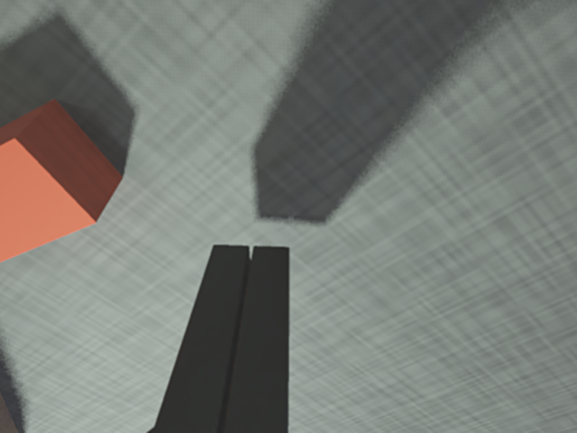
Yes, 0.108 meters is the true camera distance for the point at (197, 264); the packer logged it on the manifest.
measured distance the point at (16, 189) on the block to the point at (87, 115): 0.017 meters.
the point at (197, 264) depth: 0.108 meters.
